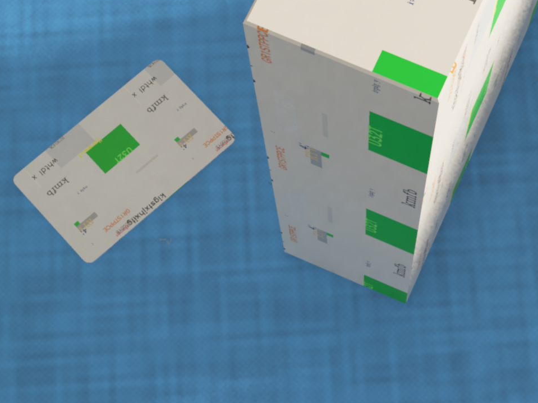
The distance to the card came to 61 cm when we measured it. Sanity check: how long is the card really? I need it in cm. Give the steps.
Depth ≈ 61.0 cm (from the question)
Opposite edges: (49, 222), (197, 97)
Apparent span = √((197 − 49)² + (222 − 97)²) = 194 px
Focal length ≈ 1320 px
Real span = depth × apparent span / focal length = 61.0 × 194 / 1320 = 9.0 cm
